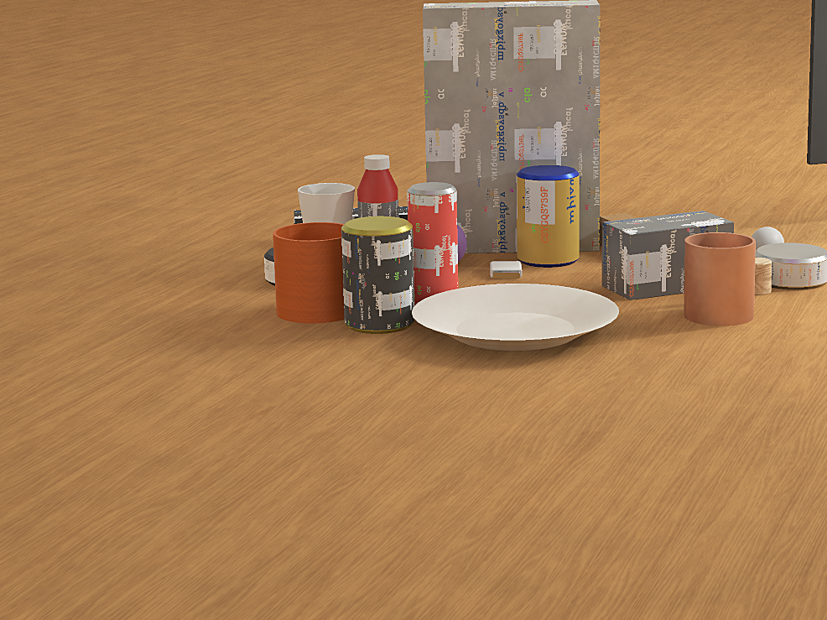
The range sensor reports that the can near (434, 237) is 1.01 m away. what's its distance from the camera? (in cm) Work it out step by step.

Distance from the camera ≈ 101.0 cm (from the question)
There's nothing to calculate: the depth is 101.0 cm.
